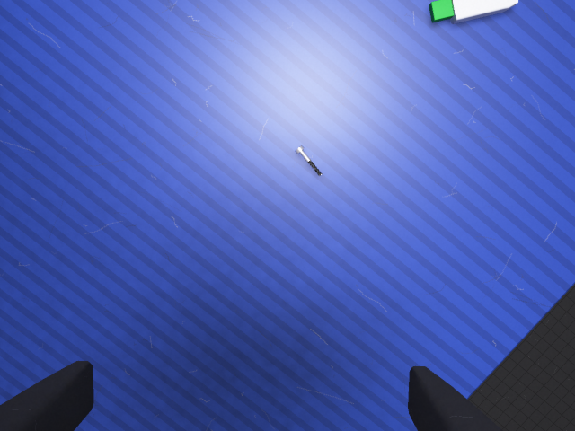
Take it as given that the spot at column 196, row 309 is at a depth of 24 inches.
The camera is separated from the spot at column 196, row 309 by 24 inches.
